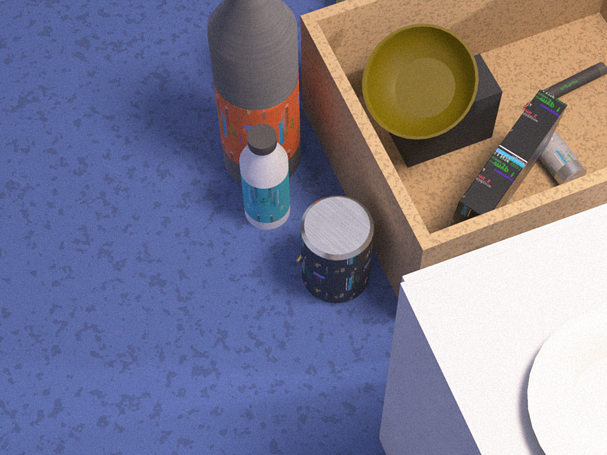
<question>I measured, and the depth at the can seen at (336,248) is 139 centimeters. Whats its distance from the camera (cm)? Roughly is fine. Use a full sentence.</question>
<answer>The can seen at (336,248) sits 139 centimeters from the camera.</answer>
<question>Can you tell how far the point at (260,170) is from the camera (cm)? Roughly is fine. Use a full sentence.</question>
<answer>The point at (260,170) has a depth from the camera of 143 centimeters.</answer>
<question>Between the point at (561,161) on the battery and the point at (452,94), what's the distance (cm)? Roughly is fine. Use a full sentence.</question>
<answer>The distance from the point at (561,161) on the battery to the point at (452,94) is 18 centimeters.</answer>
